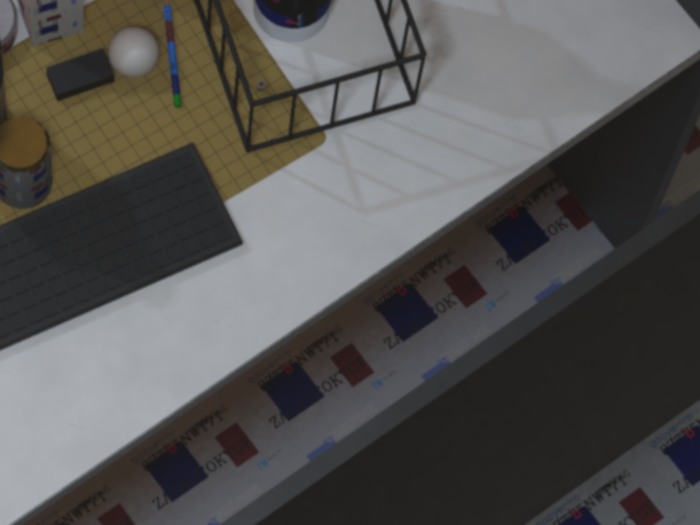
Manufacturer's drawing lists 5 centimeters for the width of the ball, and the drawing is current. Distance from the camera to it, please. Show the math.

True span: about 5.0 cm (your figure)
Edge pixels: (109, 52), (158, 52)
Apparent span = 158 - 109 = 49 px
Focal length: about 3370 px
Distance = focal length * true span / apparent span = 3370 * 5.0 / 49 = 343.9 cm
